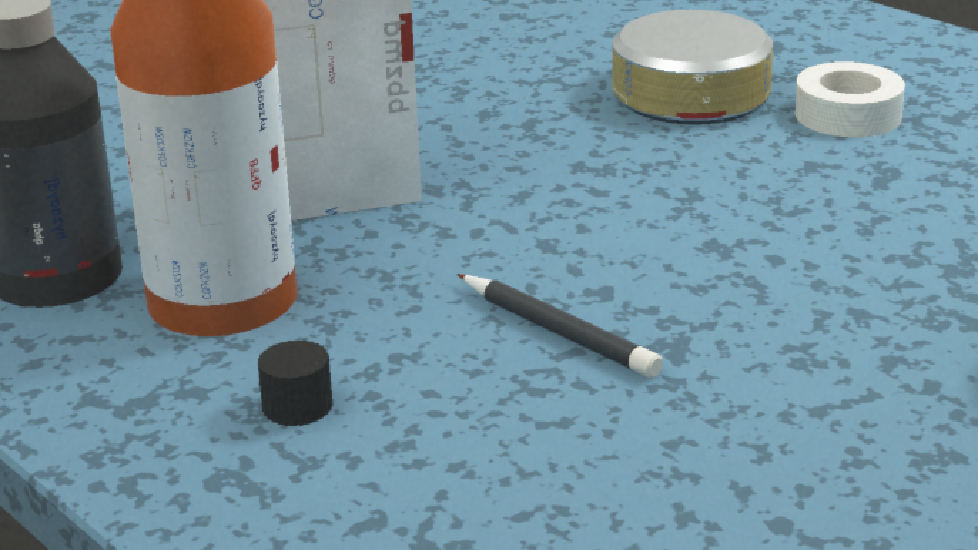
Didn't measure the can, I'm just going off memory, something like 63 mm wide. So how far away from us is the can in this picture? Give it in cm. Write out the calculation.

True span ≈ 8.2 cm
Endpoints: (613, 66), (771, 66)
Apparent span = 771 − 613 = 158 px
Focal length ≈ 1670 px
Distance = focal length × true span ÷ apparent span = 1670 × 8.2 ÷ 158 = 86.7 cm
